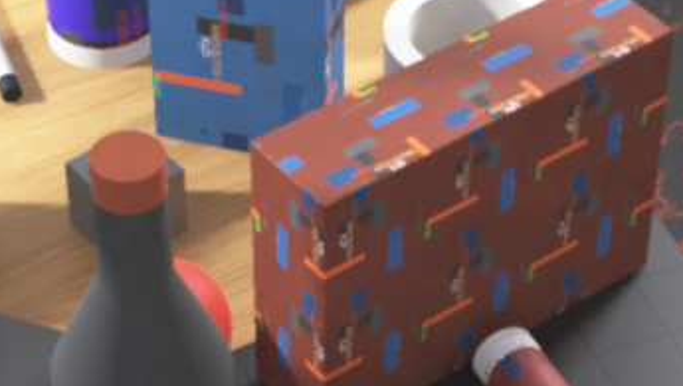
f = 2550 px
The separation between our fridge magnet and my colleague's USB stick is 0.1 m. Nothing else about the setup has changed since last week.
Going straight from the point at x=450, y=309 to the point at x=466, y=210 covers 0.06 m.
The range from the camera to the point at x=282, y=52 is 1.37 m.
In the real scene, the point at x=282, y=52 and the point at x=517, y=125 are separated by 0.2 m, point to point.
